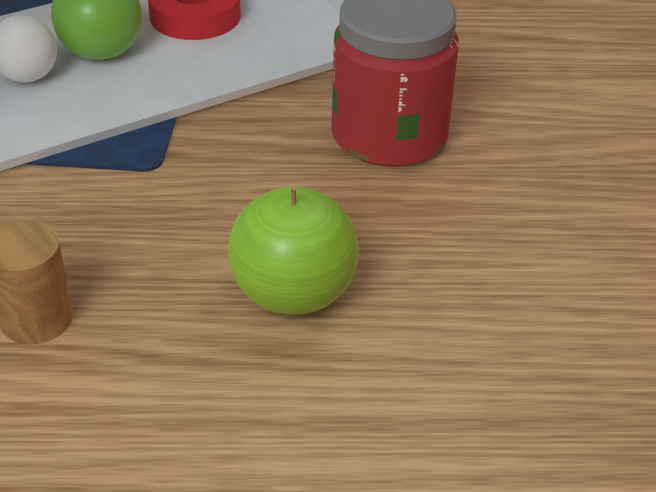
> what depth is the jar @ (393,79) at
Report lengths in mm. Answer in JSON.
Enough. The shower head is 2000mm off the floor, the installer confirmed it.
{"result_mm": 666}
